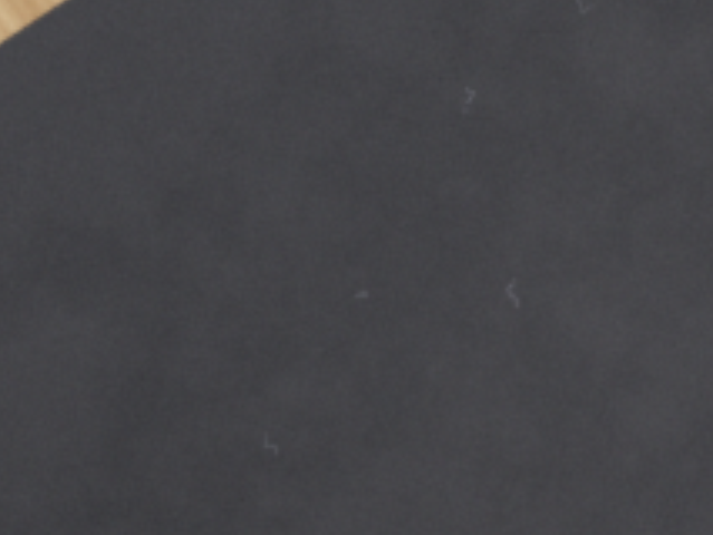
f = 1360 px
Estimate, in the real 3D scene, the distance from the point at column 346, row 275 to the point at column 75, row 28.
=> 0.078 metres.
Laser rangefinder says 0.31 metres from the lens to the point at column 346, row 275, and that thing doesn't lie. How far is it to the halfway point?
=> 0.155 metres.
